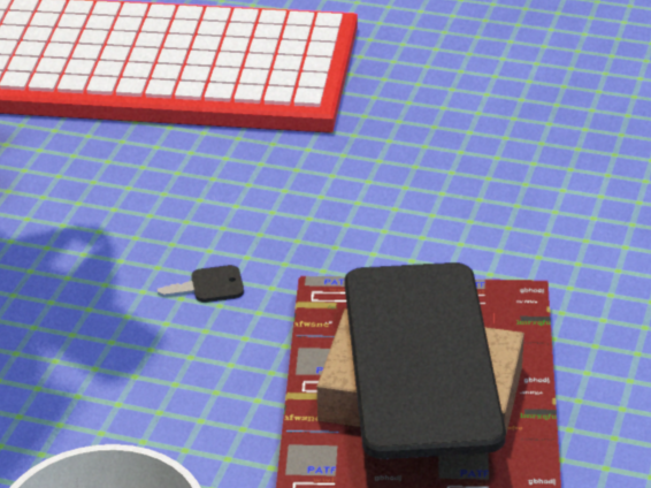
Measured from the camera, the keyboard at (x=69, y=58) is 125.5 centimetres away.
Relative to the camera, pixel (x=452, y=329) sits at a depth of 97 centimetres.
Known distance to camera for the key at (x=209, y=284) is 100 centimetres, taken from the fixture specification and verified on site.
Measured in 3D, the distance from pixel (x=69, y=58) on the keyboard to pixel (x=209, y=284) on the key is 23.2 centimetres.
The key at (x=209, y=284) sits 100 centimetres from the camera.
